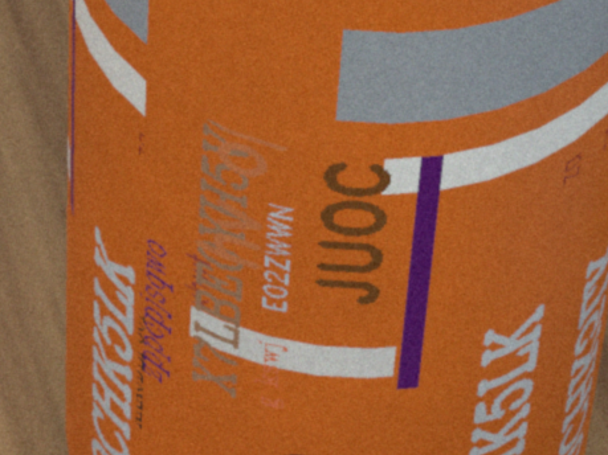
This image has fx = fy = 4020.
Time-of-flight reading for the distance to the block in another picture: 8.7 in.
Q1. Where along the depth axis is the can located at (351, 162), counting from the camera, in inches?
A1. around 16.8 in

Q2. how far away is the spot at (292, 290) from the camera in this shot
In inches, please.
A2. around 17.5 in

